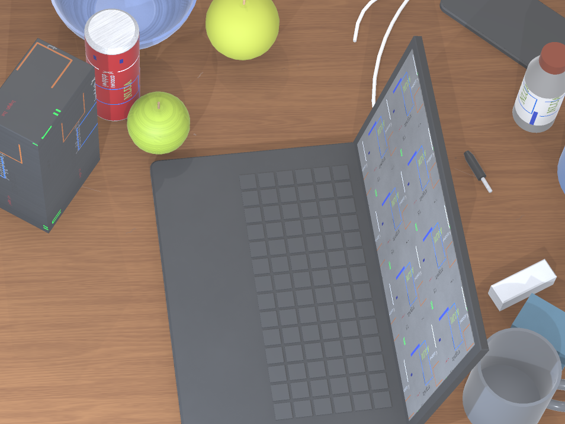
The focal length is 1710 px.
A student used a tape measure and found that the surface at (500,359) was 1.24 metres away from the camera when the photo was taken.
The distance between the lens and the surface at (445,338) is 1.15 metres.
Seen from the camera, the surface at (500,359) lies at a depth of 1.24 metres.
